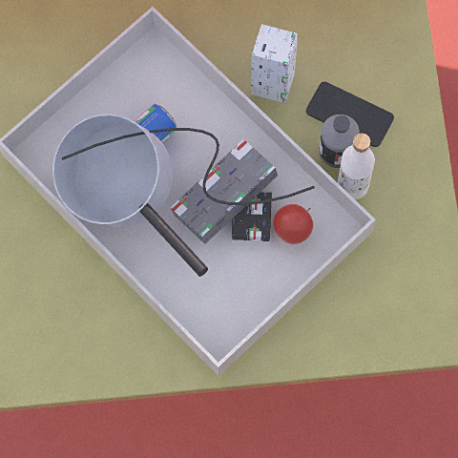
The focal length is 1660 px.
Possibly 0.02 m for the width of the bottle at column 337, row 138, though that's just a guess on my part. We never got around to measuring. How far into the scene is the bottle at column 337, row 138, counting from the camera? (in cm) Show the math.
Physical size: about 5.6 cm
Edges: (321, 132), (348, 146)
Apparent size = sqrt((348 - 321)^2 + (146 - 132)^2) = 30 px
Distance = focal length * physical size / apparent size = 1660 * 5.6 / 30 = 309.9 cm
